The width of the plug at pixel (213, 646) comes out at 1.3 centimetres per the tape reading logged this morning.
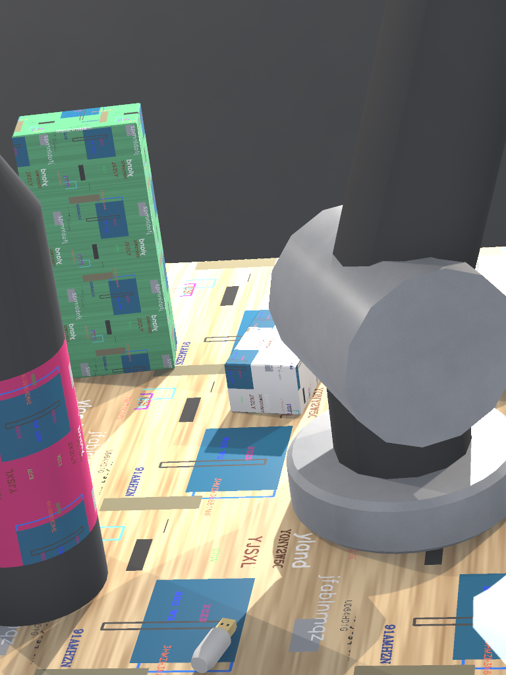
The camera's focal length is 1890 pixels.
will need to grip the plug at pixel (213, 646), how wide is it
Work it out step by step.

Actual size = 1.3 cm (from the question)
Answer: 1.3 cm
